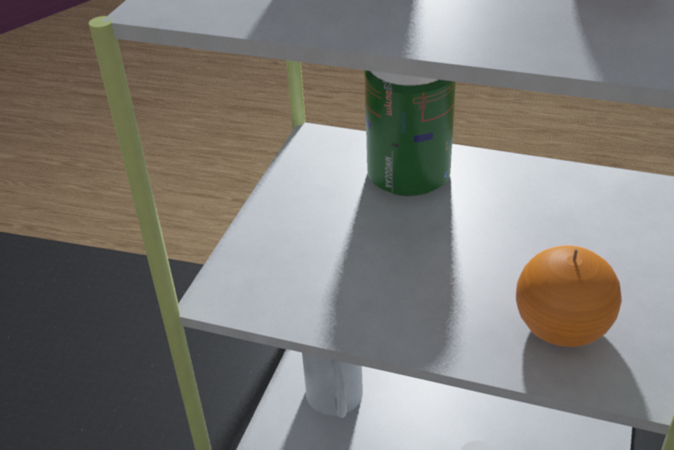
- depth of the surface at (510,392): 0.635 m
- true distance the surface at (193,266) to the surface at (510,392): 0.635 m
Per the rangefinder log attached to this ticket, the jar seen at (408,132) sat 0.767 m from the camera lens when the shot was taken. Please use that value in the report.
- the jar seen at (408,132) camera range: 0.767 m
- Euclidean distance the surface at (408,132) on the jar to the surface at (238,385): 0.408 m
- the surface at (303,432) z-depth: 0.935 m
